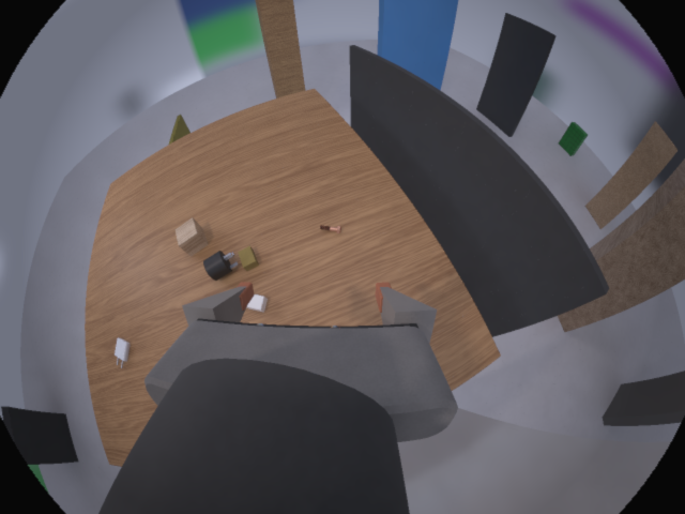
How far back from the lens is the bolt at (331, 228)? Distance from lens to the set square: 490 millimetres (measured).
402 millimetres
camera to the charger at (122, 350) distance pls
297 millimetres
